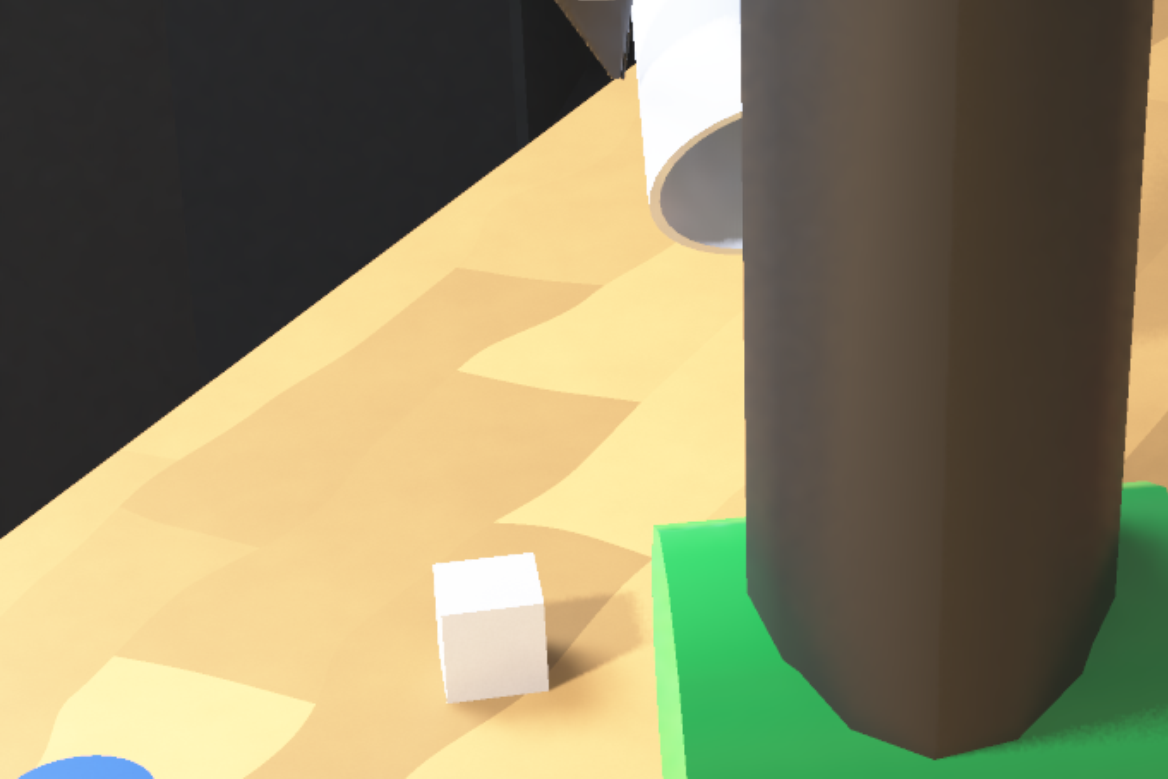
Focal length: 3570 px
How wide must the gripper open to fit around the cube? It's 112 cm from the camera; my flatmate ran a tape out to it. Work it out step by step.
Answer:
Distance from the camera = 112.0 cm (your figure)
Endpoints: (437, 634), (544, 621)
Span in the image = sqrt((544 - 437)**2 + (634 - 621)**2) = 108 px
True span = distance from the camera * span in the image / focal length = 112.0 * 108 / 3570 = 3.4 cm
